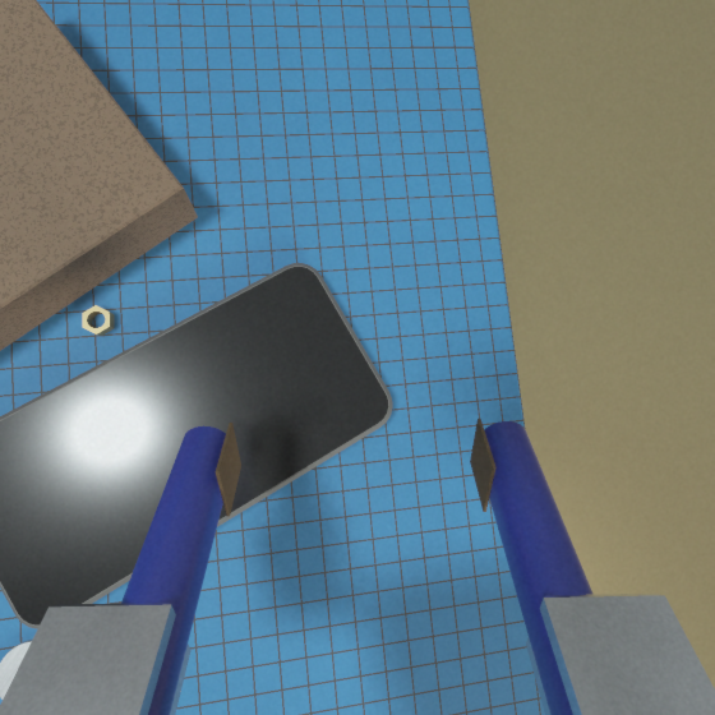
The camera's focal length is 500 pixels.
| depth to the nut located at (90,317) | 19 centimeters |
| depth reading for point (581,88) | 126 centimeters |
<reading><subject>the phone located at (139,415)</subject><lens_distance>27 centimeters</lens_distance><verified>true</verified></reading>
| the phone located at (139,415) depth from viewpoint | 27 centimeters |
